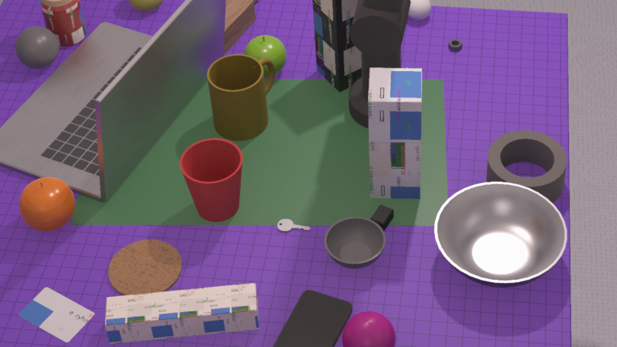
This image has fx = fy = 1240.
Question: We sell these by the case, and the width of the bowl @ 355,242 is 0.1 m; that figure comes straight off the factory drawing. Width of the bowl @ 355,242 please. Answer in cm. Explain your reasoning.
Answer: True span ~ 10.0 cm, as given
Answer: 10.0 cm
